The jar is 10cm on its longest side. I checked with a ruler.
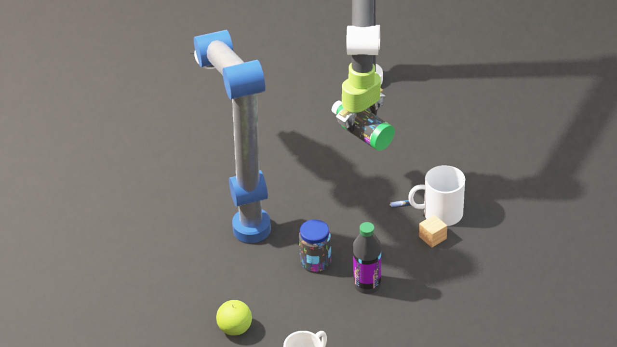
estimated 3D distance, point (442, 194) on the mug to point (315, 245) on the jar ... 27cm
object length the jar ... 10cm
